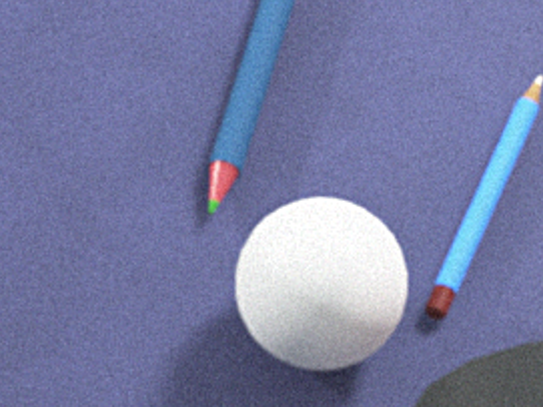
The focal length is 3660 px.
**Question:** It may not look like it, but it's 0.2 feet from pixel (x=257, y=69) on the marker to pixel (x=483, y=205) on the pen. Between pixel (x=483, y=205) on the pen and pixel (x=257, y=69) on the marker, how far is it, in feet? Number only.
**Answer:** 0.2

